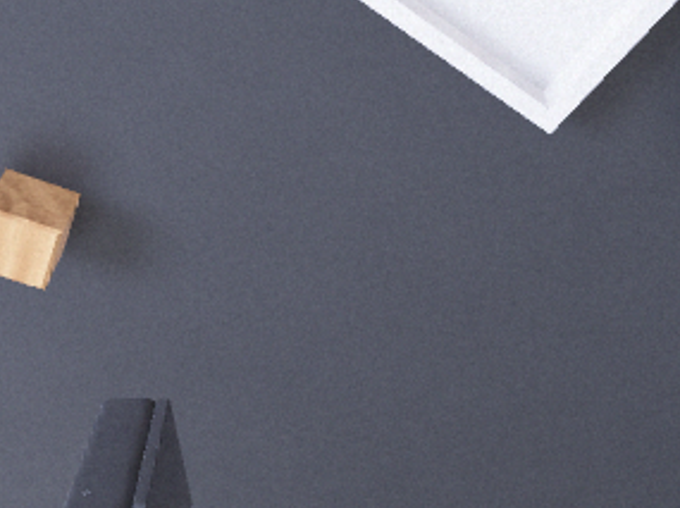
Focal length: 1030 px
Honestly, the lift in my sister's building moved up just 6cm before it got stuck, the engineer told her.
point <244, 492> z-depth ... 43.1cm
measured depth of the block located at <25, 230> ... 32.9cm
